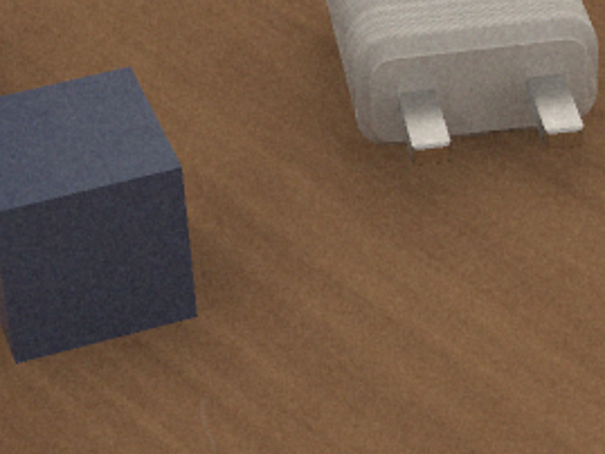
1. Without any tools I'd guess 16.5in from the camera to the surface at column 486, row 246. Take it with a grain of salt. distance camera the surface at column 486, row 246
Measured from the camera, the surface at column 486, row 246 is 14.9in away.
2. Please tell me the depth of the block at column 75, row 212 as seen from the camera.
In camera coordinates, the block at column 75, row 212 has a depth of 13.8in.
